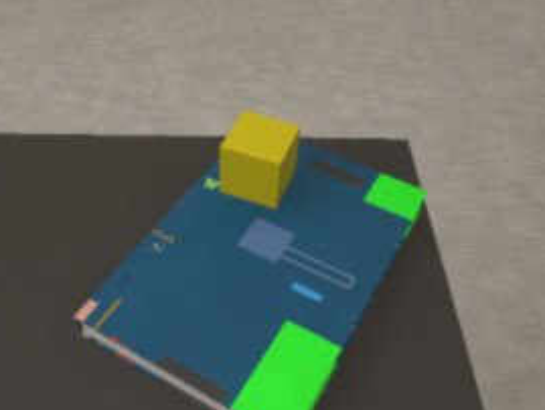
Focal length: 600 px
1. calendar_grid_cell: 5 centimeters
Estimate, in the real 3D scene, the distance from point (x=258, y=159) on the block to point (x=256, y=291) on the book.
My estimate is 7 centimeters.
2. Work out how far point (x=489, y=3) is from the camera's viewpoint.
Looks like 228 centimeters.
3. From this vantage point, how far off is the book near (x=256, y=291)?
Close to 32 centimeters.
